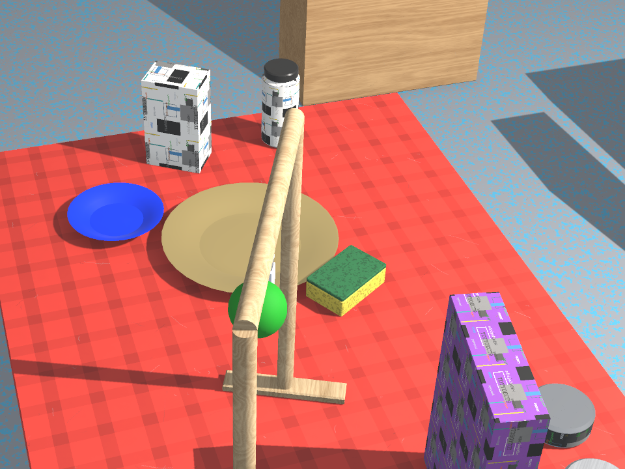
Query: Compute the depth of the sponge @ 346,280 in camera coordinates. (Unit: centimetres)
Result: 157.5 cm
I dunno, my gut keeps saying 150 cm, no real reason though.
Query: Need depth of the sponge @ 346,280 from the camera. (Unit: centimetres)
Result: 157.5 cm
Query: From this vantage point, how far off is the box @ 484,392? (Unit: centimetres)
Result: 109.2 cm
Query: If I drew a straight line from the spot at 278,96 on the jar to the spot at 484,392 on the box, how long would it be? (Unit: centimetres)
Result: 85.2 cm
